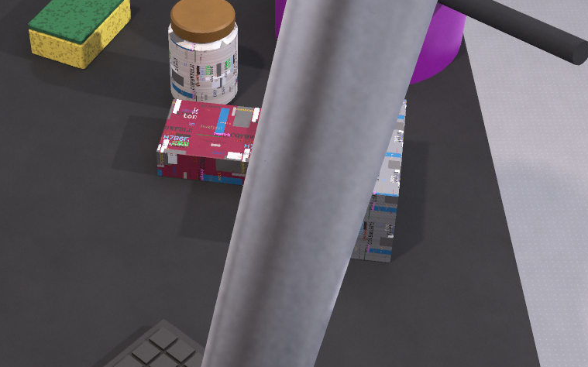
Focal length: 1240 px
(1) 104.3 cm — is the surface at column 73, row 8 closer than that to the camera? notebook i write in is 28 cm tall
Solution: no
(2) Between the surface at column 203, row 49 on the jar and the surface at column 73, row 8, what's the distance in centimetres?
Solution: 18.6 cm
